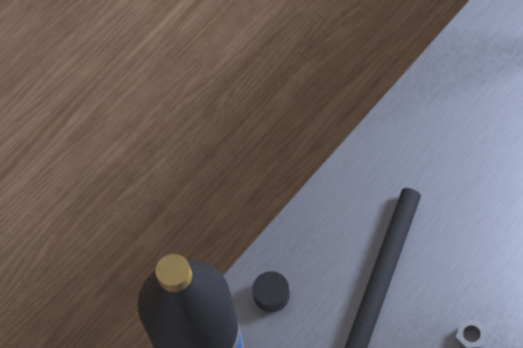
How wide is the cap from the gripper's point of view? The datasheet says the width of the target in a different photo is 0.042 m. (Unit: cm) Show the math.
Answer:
Distance ~ 130.9 cm
Endpoints: (253, 295), (288, 288)
Span in pixels = sqrt((288 - 253)**2 + (295 - 288)**2) = 36 px
Focal length ~ 1140 px
Actual span = distance * span in pixels / focal length = 130.9 * 36 / 1140 = 4.1 cm
